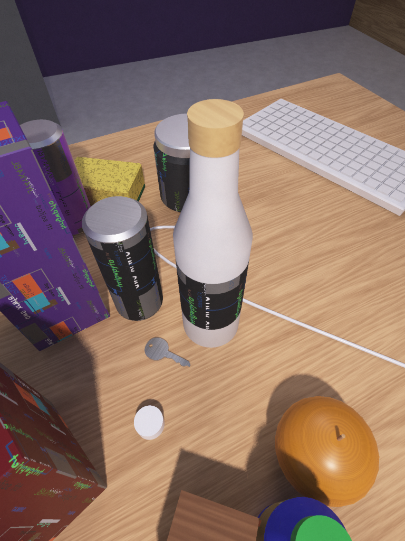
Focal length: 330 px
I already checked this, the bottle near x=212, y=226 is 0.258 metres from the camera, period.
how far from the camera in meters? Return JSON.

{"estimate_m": 0.258}

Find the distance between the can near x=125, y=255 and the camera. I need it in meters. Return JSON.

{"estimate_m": 0.323}

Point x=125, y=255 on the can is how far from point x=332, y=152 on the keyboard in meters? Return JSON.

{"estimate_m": 0.471}

